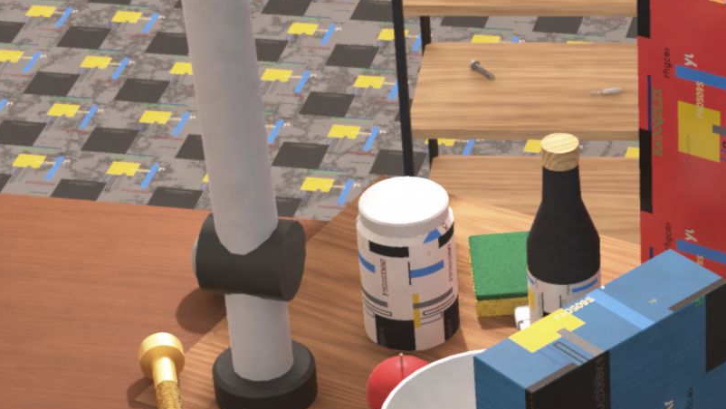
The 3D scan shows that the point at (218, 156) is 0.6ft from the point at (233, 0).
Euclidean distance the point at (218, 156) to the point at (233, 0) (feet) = 0.6
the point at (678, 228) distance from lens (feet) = 9.6
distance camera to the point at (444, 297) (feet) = 9.5
